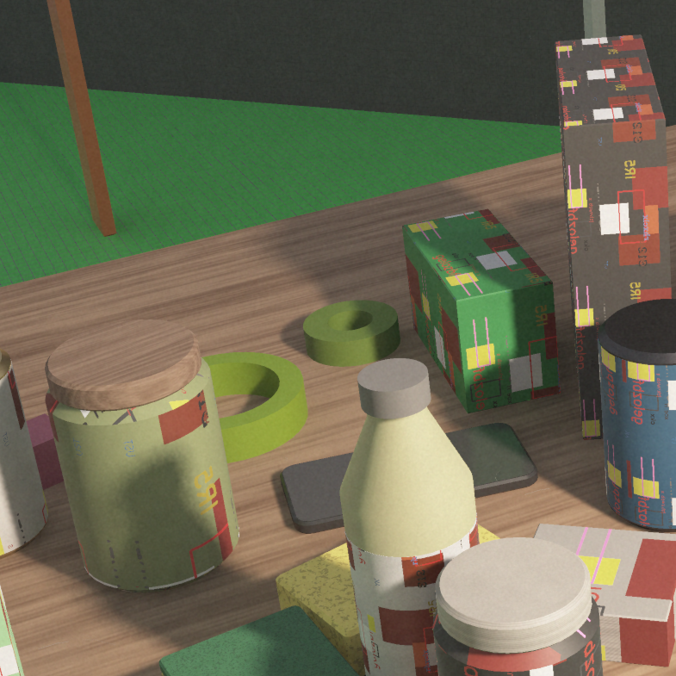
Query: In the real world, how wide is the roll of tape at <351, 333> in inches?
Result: 2.5
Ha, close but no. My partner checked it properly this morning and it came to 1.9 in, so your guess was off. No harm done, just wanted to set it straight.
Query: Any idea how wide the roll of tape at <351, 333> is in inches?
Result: 1.9
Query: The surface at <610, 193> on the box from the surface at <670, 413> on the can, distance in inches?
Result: 4.1
